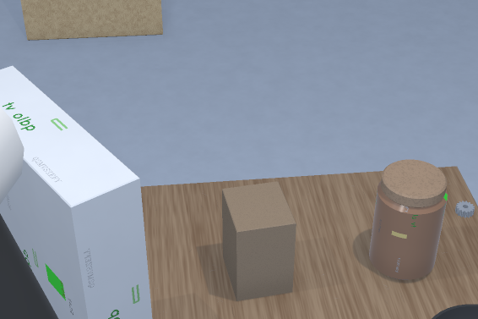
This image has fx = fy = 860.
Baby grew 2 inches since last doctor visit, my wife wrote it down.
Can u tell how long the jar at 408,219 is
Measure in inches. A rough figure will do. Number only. 5
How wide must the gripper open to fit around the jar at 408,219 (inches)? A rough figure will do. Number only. 3
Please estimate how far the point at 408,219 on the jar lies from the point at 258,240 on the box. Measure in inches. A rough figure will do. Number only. 6
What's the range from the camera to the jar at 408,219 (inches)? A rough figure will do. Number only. 35
